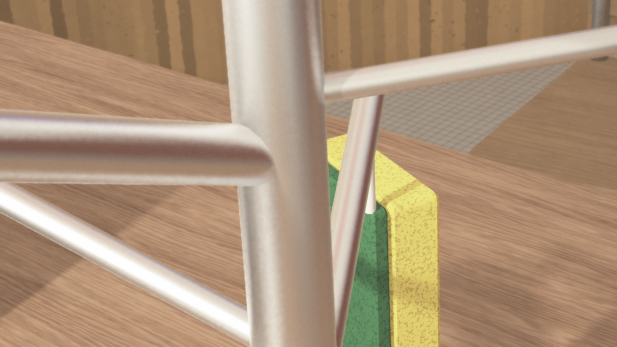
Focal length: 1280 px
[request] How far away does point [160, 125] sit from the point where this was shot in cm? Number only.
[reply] 23.5
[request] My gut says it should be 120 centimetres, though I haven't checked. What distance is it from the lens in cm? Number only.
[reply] 23.5
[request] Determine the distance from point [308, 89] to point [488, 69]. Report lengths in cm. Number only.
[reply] 3.8
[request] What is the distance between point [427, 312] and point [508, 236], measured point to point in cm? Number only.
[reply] 35
